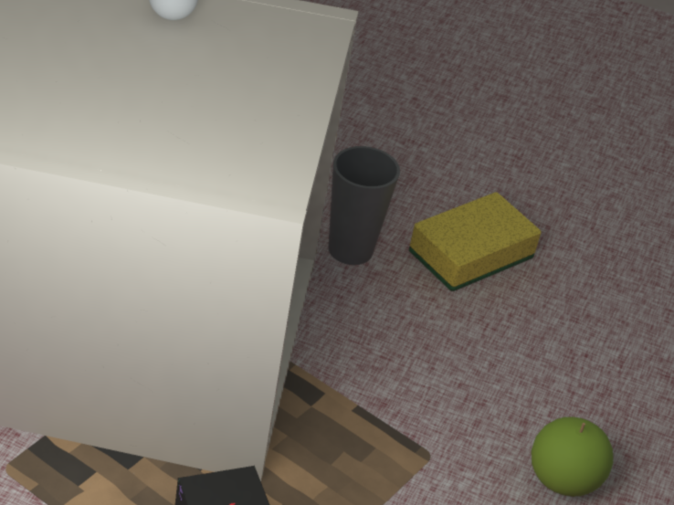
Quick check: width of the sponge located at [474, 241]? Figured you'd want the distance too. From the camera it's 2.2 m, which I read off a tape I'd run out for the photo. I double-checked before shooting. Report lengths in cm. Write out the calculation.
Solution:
Distance = 220.0 cm, as given
Edges: (460, 205), (489, 276)
Size in pixels = sqrt((489 - 460)^2 + (276 - 205)^2) = 77 px
Focal length ≈ 1620 px
Physical size = distance * size in pixels / focal length = 220.0 * 77 / 1620 = 10.5 cm
